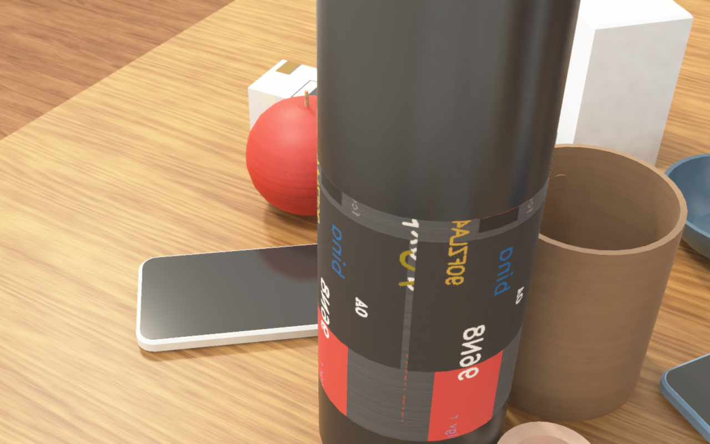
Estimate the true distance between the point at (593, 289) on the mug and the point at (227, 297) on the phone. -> 20.1 centimetres
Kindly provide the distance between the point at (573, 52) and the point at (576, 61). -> 0.6 centimetres
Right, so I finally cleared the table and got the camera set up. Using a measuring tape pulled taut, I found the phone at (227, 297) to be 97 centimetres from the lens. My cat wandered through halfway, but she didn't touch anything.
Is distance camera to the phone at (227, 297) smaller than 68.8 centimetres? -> no
